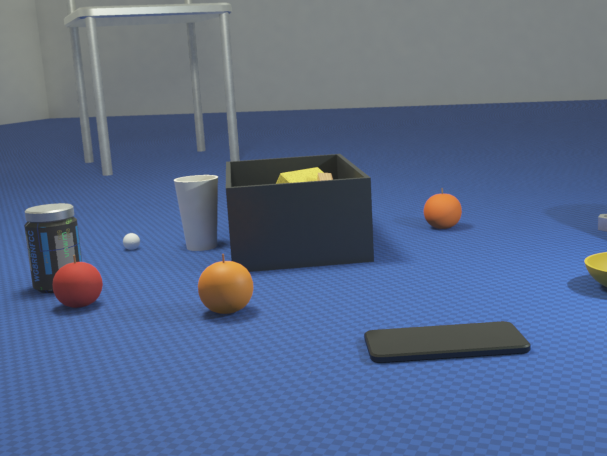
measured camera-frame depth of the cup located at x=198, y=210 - 120.8 cm.
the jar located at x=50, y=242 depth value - 101.8 cm.
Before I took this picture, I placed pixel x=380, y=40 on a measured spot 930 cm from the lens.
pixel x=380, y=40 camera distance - 930 cm.
